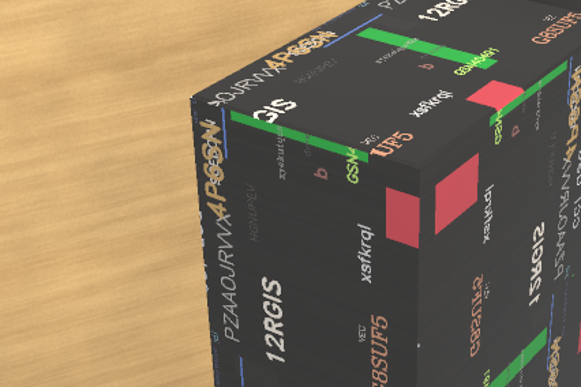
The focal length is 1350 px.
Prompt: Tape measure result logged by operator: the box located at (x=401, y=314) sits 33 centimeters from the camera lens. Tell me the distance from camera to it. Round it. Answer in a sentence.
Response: Along the camera's viewing axis, the box located at (x=401, y=314) is 33 centimeters out.

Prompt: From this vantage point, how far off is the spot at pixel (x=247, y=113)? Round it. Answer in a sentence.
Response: The distance between the lens and the spot at pixel (x=247, y=113) is 33 centimeters.

